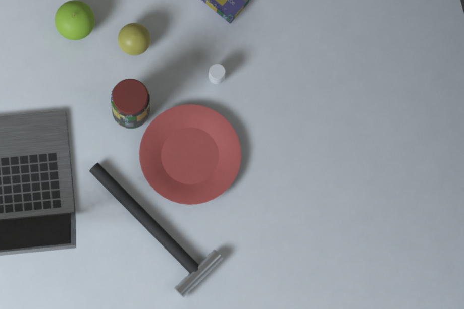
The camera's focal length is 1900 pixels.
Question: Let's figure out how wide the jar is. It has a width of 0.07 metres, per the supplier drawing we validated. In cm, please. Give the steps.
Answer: Real size = 7.0 cm (given)
Answer: 7.0 cm
